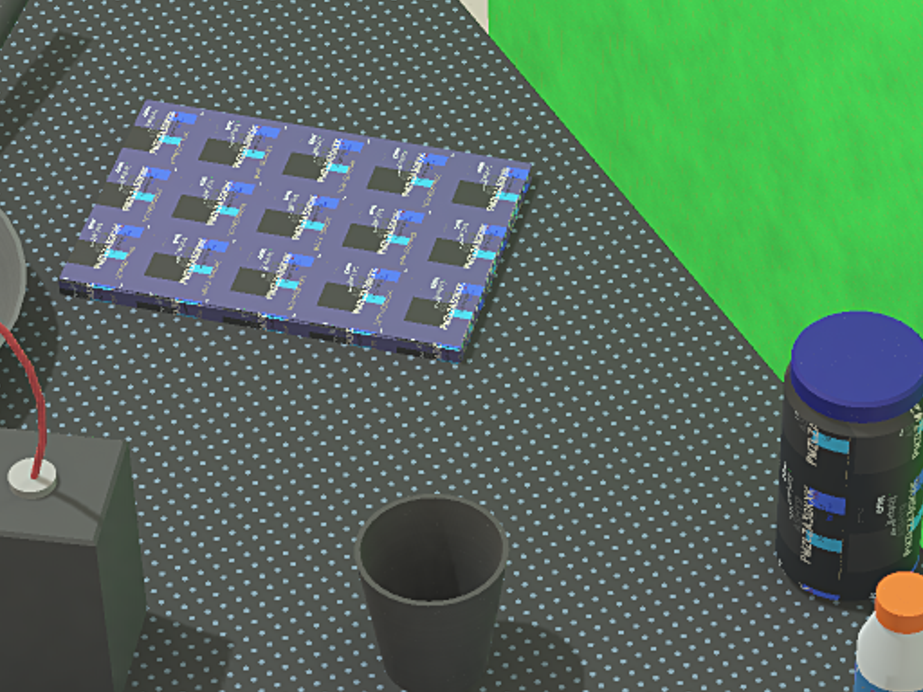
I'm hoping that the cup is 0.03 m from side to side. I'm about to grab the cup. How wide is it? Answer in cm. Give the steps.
Depth ≈ 211.0 cm
Endpoints: (371, 611), (503, 576)
Size in pixels = √((503 - 371)² + (611 - 576)²) = 137 px
Focal length ≈ 4170 px
Physical size = depth · size in pixels / focal length = 211.0 · 137 / 4170 = 6.9 cm
